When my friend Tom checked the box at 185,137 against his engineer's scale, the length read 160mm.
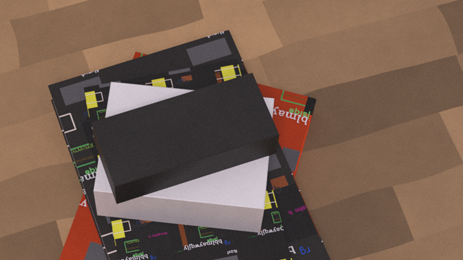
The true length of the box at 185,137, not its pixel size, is 160mm.
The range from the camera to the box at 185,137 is 1041mm.
